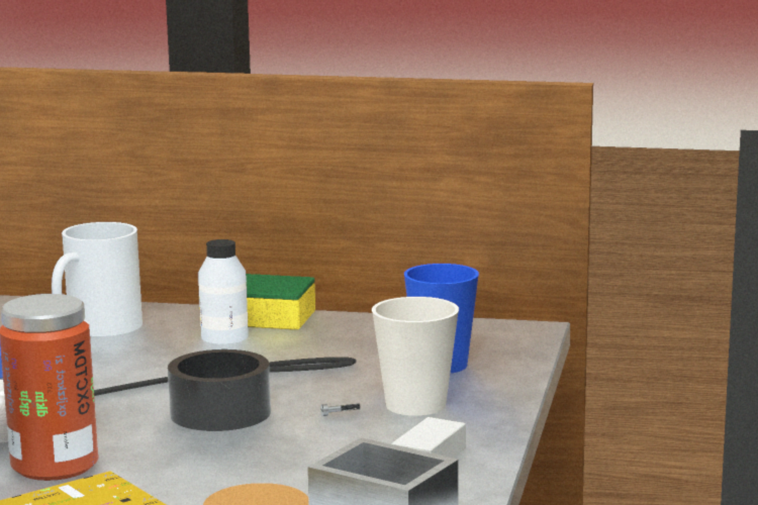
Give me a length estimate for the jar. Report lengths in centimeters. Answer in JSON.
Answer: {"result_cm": 16}
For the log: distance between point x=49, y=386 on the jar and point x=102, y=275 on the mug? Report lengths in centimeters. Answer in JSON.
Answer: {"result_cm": 41}
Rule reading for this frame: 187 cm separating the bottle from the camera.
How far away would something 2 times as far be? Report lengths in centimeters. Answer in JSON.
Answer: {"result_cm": 374}
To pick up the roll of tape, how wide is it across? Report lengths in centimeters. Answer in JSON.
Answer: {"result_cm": 9}
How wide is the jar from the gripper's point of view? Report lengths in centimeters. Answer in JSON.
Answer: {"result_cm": 7}
